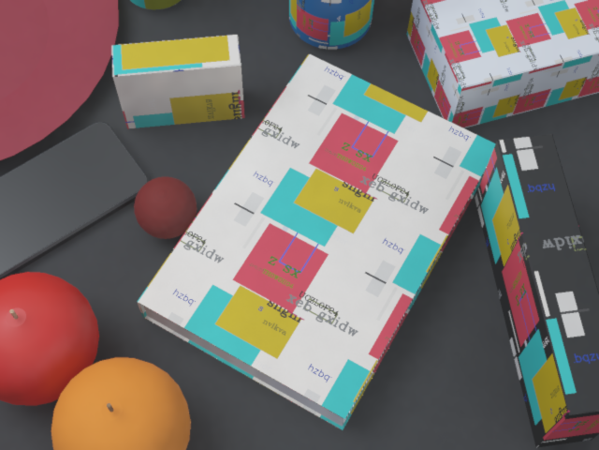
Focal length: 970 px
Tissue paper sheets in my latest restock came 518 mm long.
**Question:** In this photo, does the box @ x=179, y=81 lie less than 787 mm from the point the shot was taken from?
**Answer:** yep

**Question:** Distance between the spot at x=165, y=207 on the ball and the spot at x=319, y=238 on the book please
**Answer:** 105 mm

